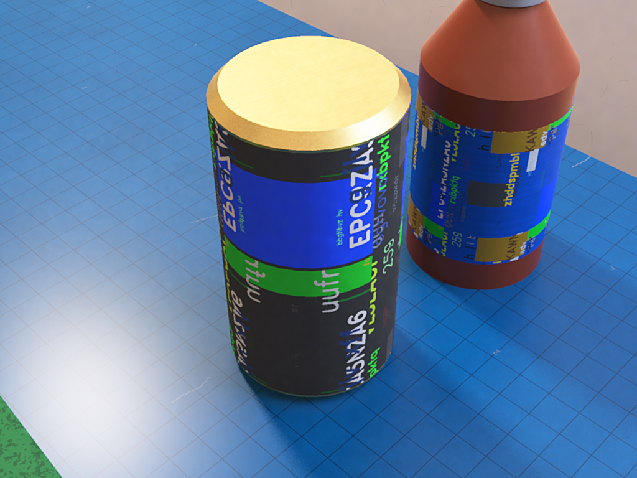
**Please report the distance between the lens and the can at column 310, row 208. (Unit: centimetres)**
28

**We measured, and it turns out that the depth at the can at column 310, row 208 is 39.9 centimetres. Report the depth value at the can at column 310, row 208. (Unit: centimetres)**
39.9

